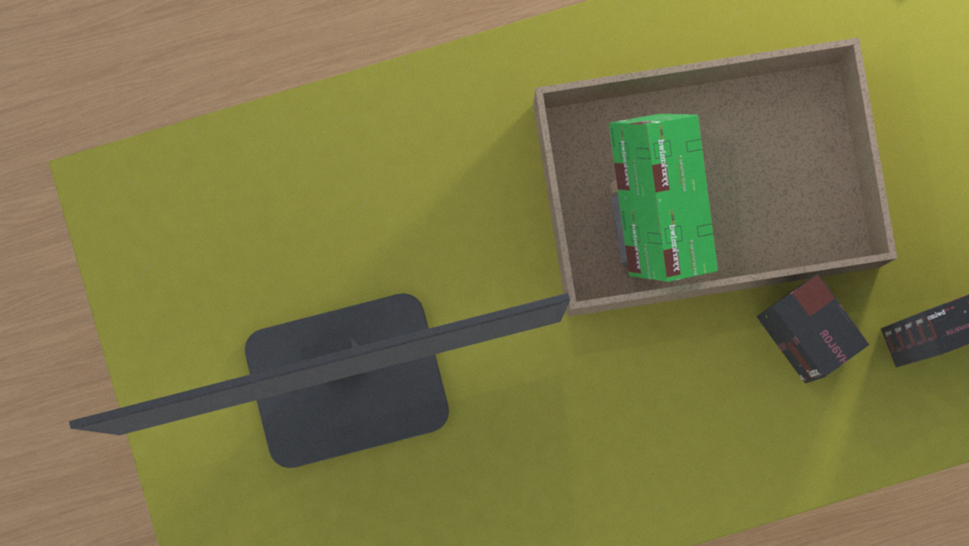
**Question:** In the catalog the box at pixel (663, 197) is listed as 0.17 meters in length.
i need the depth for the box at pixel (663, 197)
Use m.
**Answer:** ~2.41 meters

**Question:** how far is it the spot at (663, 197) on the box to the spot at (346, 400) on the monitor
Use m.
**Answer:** ~0.42 meters

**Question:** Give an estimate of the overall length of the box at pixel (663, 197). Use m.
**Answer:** 0.17 meters

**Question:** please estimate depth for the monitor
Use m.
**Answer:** ~2.55 meters

